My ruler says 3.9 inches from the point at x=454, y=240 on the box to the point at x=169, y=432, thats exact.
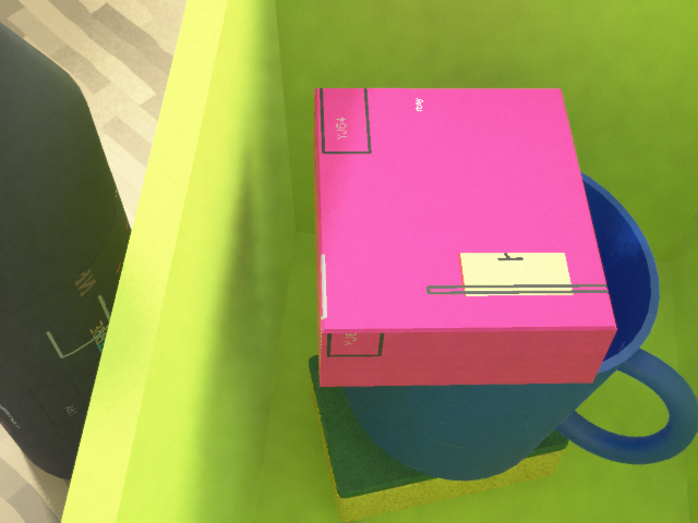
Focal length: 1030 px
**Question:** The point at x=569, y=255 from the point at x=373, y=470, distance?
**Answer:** It comes to 6.1 inches.

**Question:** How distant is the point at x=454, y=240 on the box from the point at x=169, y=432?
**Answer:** According to the information above, 3.9 inches.

